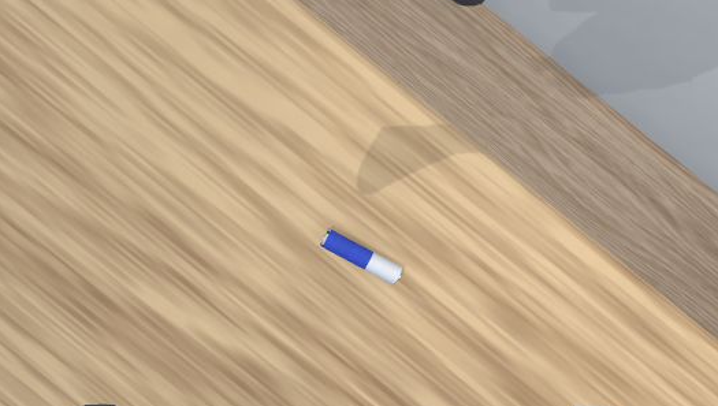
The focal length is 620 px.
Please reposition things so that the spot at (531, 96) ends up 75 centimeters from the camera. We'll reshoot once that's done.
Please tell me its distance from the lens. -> 104.1 centimeters
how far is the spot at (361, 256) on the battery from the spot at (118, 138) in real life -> 14.5 centimeters
